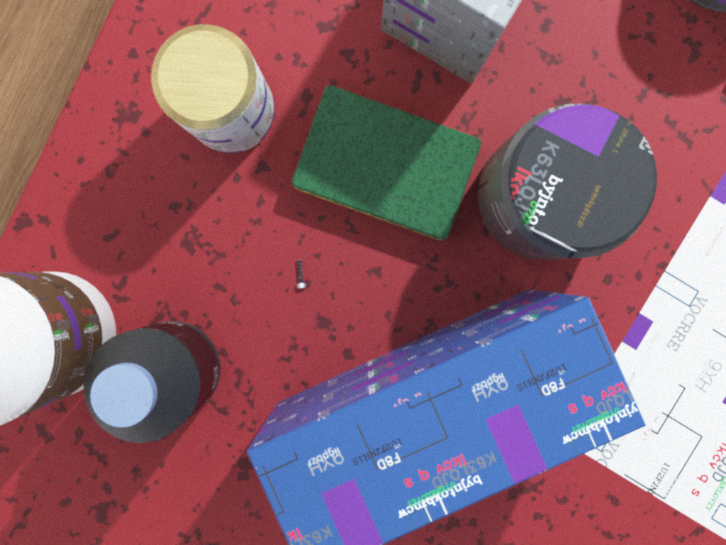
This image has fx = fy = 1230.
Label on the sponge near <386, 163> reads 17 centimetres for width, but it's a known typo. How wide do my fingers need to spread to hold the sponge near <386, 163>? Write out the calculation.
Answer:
Distance ≈ 71.9 cm
Edge pixels: (368, 214), (404, 111)
Span in the image = √((404 - 368)² + (214 - 111)²) = 109 px
Actual span = distance · span in the image / focal length = 71.9 · 109 / 1230 = 6.4 cm
